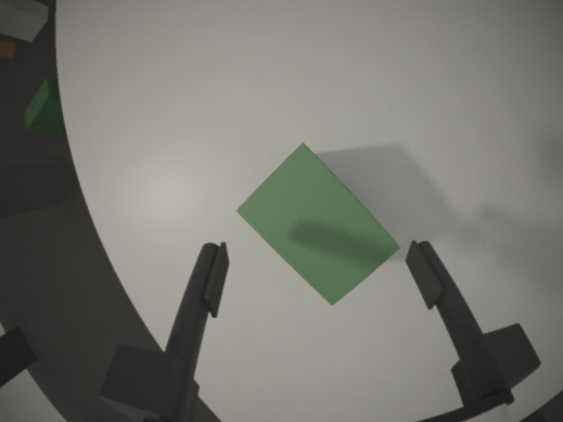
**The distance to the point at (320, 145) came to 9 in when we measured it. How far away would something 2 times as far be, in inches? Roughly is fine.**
Going by the figure you gave, it's 18 in.

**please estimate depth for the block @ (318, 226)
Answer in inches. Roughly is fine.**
That's 6 in.

